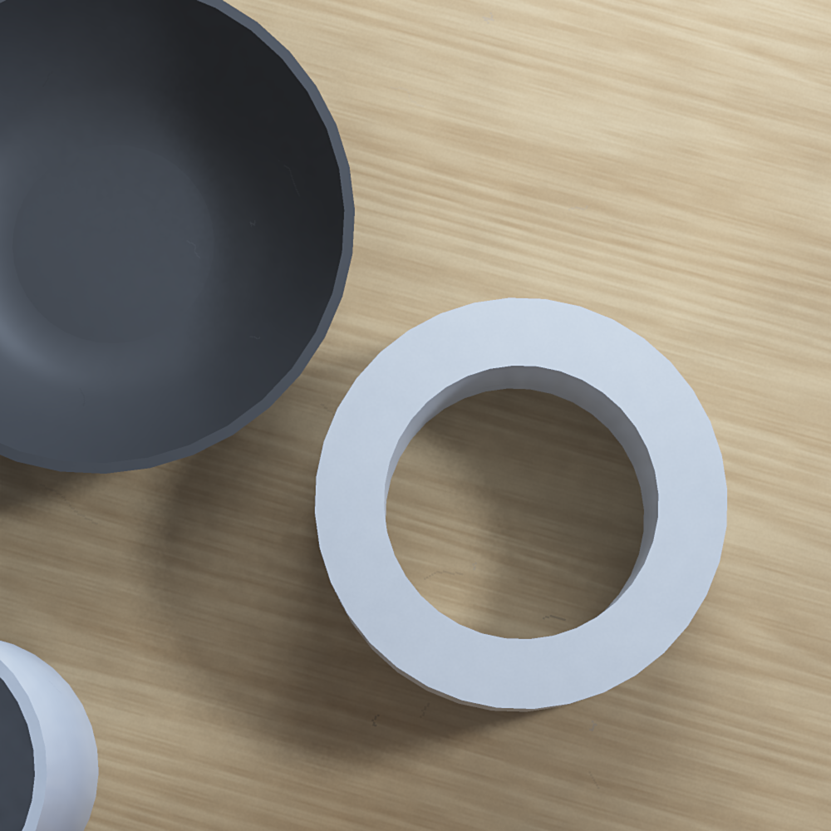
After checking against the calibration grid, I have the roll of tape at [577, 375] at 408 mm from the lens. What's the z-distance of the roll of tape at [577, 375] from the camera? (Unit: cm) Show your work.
Depth = 40.8 cm (from the question)
There's nothing to calculate: the depth is 40.8 cm.
